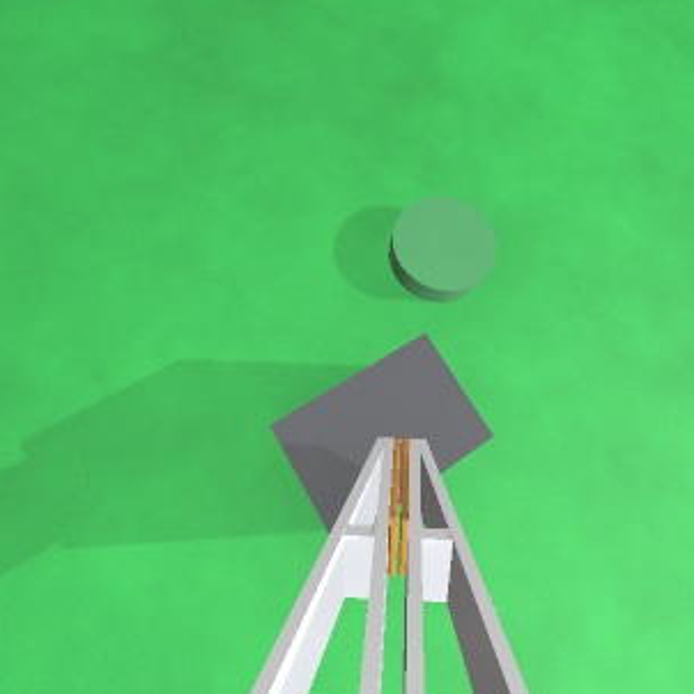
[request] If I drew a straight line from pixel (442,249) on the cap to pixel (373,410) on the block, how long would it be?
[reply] 74 millimeters.
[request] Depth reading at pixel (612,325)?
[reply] 172 millimeters.
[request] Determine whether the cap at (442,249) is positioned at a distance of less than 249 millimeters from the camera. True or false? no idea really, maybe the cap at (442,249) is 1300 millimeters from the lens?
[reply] True.
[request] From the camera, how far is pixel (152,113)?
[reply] 192 millimeters.
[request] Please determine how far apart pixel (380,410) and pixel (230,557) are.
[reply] 70 millimeters.
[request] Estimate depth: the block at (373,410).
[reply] 121 millimeters.
